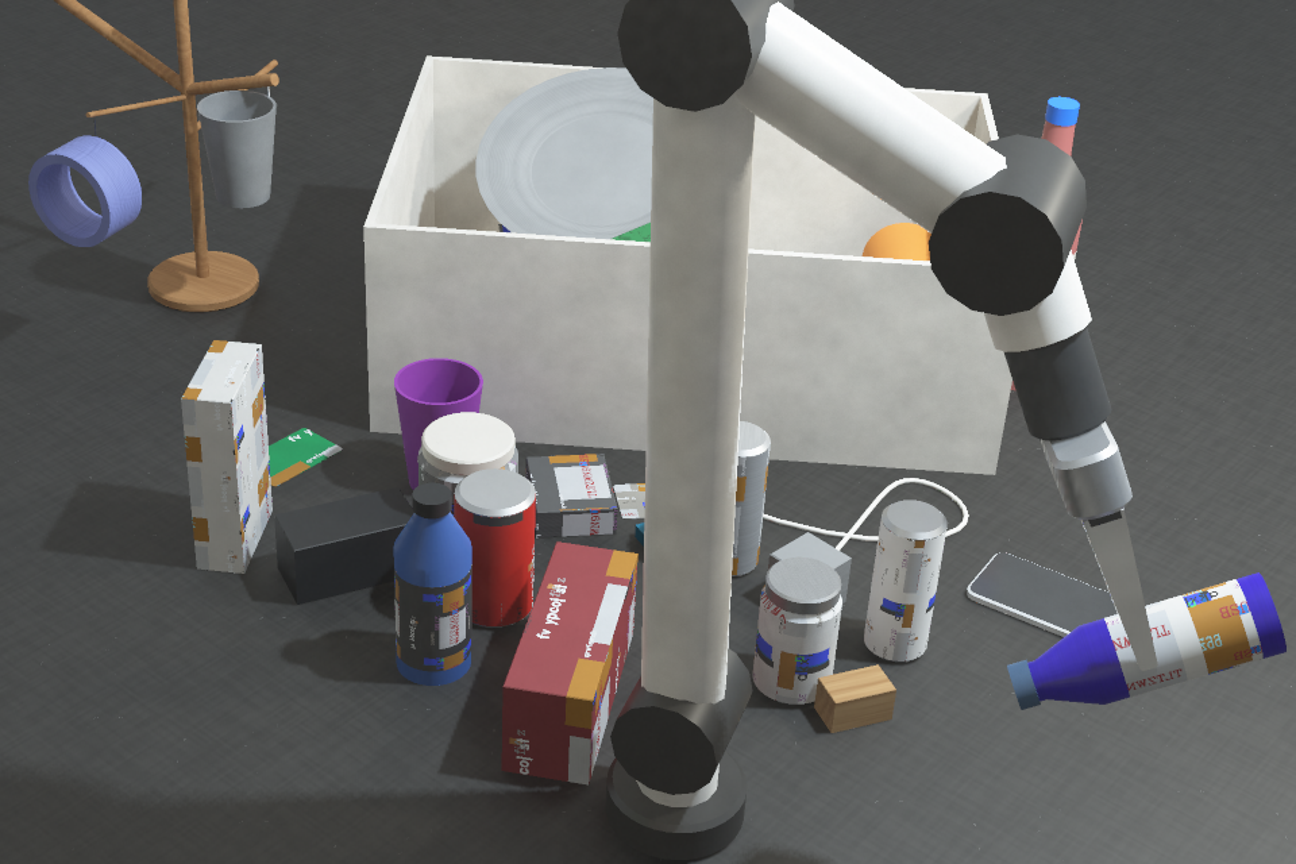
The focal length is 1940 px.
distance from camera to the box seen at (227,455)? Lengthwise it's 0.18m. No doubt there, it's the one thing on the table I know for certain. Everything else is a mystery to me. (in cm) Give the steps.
Actual size = 18.0 cm (given)
Edge pixels: (219, 340), (234, 572)
Size in the image = √((234 − 219)² + (572 − 340)²) = 232 px
Distance from the camera = focal length × actual size ÷ size in the image = 1940 × 18.0 ÷ 232 = 150.5 cm
